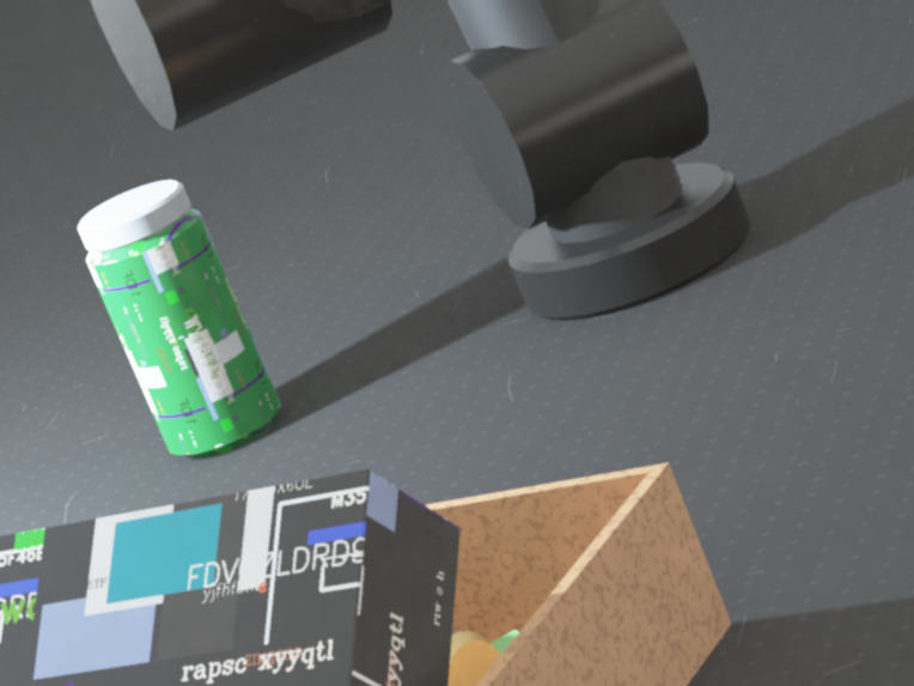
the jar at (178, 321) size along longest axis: 15 cm
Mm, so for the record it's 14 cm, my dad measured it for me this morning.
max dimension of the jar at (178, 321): 14 cm
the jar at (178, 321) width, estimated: 6 cm
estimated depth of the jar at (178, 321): 177 cm
